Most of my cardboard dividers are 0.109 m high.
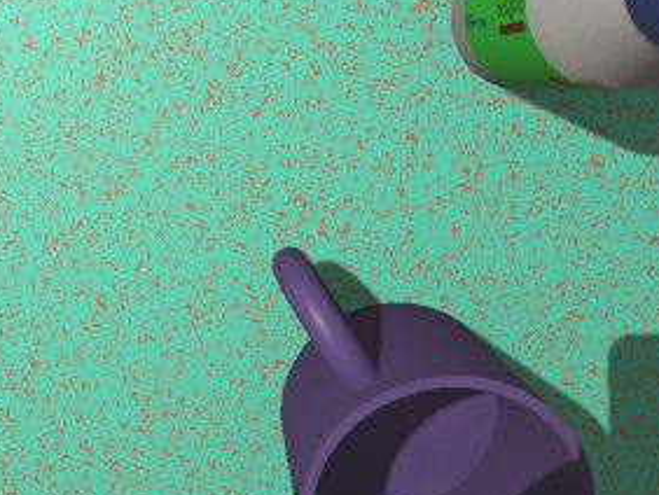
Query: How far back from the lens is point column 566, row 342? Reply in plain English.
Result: Point column 566, row 342 sits 0.302 m from the camera.
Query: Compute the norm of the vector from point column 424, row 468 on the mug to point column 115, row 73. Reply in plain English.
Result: The segment joining point column 424, row 468 on the mug and point column 115, row 73 has a length of 0.163 m.
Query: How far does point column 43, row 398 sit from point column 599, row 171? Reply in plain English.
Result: From point column 599, row 171 to point column 43, row 398 it is 0.192 m.
